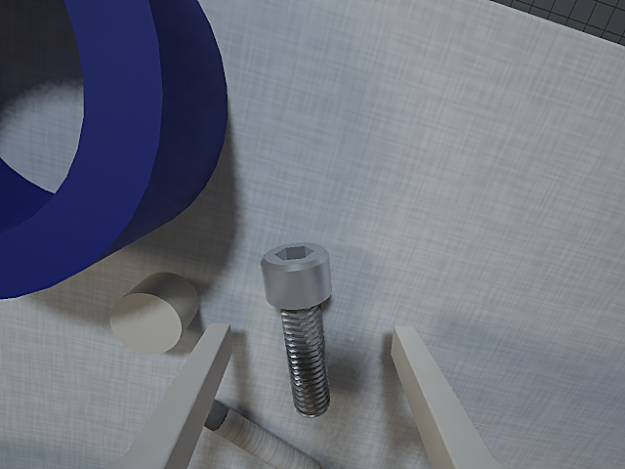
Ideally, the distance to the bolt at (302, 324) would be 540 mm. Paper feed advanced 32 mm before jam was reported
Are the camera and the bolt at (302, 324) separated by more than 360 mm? No.
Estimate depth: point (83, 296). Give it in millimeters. Roughly 124 mm.
